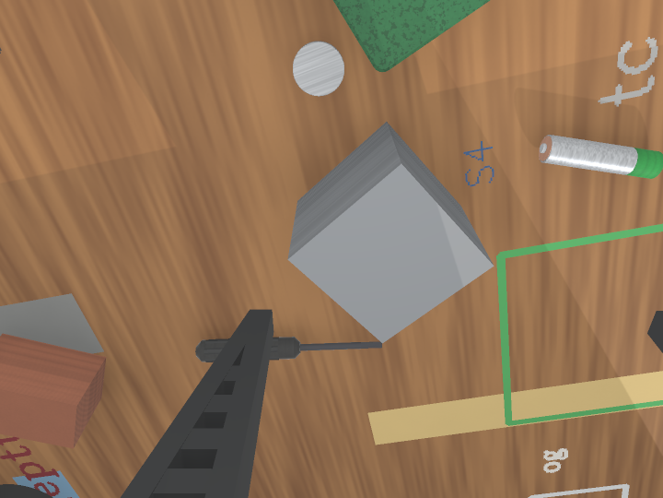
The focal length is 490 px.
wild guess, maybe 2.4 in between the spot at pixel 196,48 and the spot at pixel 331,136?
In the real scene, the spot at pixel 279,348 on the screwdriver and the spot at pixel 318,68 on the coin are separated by 4.9 in, point to point.
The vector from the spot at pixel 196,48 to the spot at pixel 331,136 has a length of 2.2 in.
